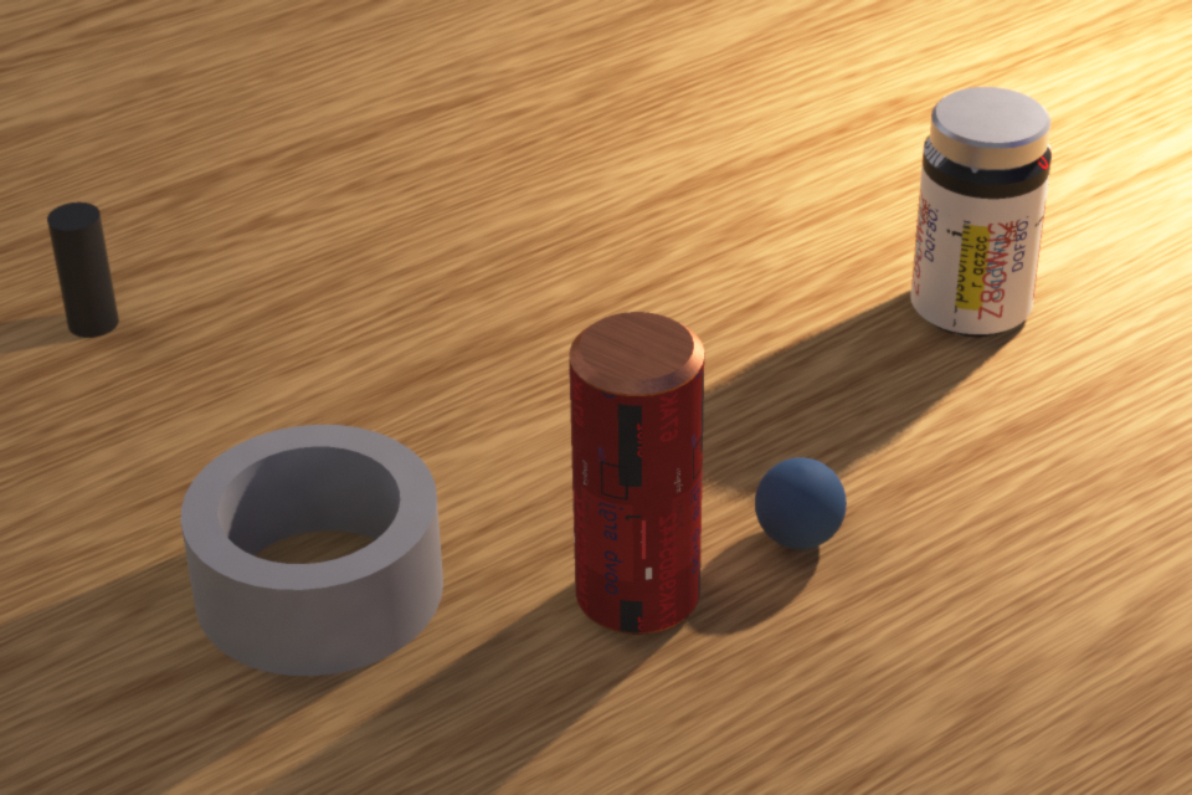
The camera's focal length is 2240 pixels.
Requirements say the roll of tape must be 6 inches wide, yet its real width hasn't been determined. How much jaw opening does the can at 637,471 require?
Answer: It's about 2 inches across.
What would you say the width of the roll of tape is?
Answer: Approximately 4 inches.
